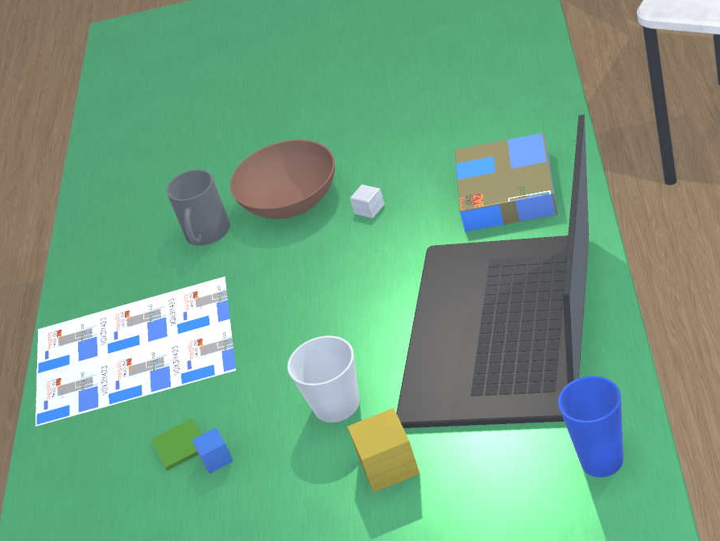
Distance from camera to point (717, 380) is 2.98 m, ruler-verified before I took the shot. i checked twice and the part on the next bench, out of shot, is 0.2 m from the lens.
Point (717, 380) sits 2.98 m from the camera.
